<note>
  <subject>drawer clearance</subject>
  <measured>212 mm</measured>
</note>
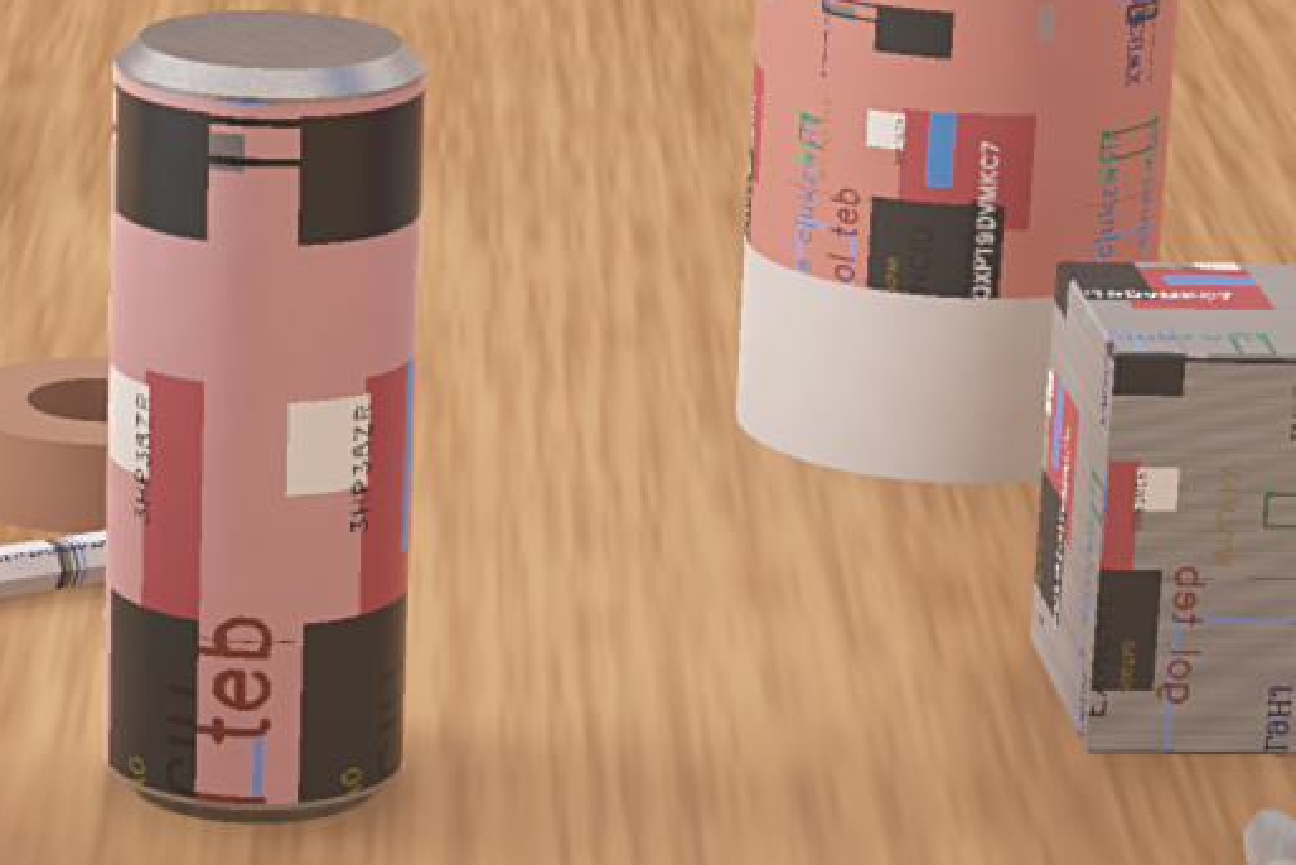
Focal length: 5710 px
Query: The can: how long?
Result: Estimated 140 mm.
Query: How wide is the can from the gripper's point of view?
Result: I'd put it at 52 mm.
